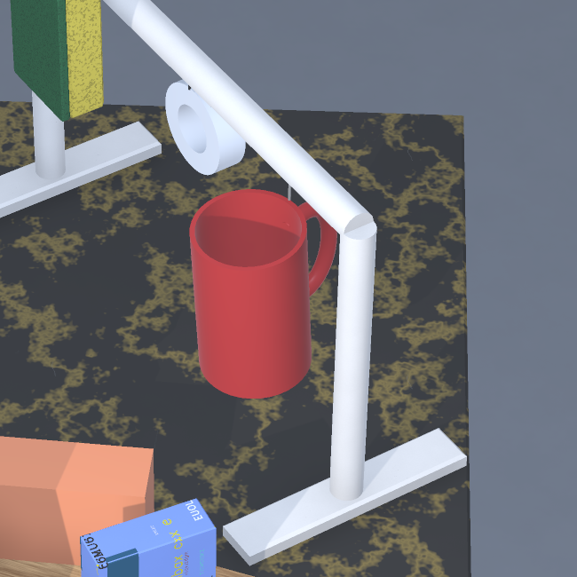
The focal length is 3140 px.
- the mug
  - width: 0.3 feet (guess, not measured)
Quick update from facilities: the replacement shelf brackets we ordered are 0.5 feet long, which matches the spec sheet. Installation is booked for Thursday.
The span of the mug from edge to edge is 0.2 feet.
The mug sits 6 feet from the camera.
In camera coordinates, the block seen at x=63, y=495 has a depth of 6.1 feet.
